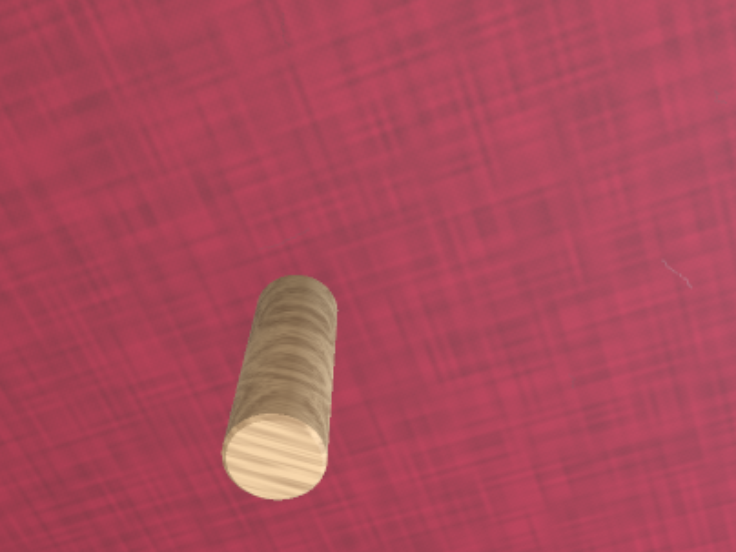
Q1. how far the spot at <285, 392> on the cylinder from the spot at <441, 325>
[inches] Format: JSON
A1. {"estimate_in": 3}

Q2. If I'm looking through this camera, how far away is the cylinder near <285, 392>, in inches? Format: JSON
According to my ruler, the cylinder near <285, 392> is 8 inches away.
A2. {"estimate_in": 8}

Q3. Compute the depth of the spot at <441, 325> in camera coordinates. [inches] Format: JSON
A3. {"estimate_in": 10}

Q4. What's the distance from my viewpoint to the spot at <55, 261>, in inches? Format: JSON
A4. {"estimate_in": 10}

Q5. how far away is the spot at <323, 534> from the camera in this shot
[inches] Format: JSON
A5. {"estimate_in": 12}

